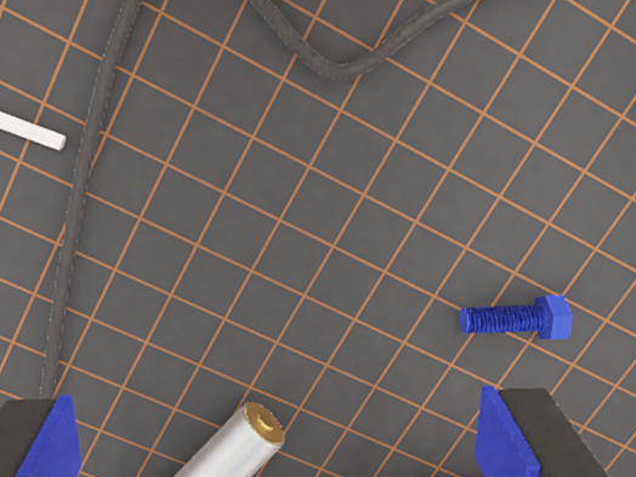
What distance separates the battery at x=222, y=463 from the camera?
~22.5 cm.

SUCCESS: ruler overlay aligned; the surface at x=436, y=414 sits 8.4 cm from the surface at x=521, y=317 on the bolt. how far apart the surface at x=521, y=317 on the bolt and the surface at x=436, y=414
8.4 cm.

